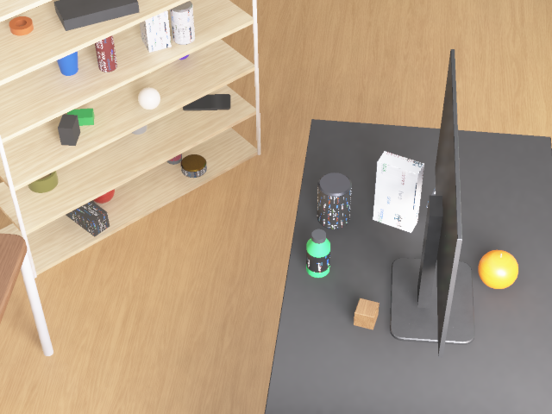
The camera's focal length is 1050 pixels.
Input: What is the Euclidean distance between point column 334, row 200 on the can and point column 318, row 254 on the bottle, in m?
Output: 0.14m.
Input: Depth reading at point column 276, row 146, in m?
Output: 3.59m.
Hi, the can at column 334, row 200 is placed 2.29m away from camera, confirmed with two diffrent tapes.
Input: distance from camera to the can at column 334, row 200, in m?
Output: 2.29m.
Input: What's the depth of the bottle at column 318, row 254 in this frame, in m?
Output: 2.21m.
